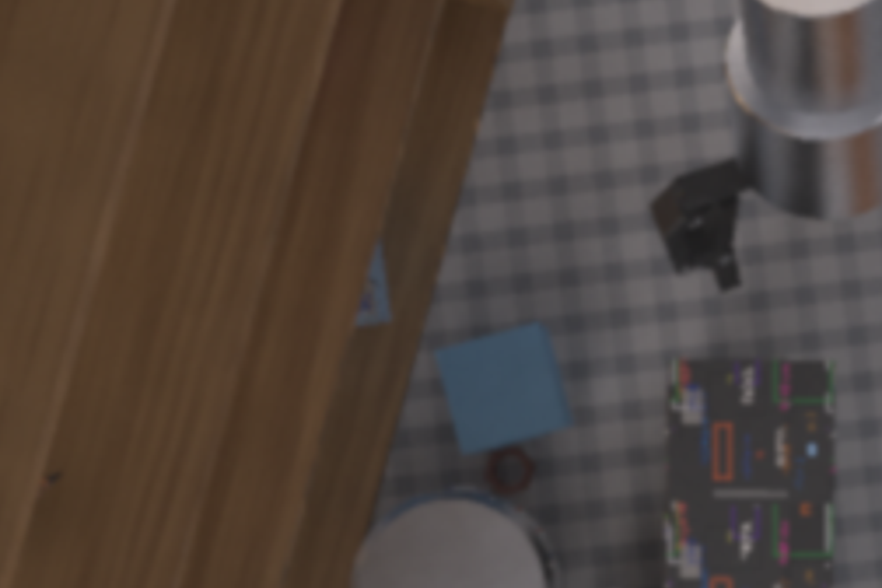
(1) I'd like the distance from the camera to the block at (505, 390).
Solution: Estimated at 39.7 inches.
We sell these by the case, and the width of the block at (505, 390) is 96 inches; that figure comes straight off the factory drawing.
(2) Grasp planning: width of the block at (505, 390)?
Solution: Roughly 1.8 inches. The 96 inches figure must have the wrong number or unit.
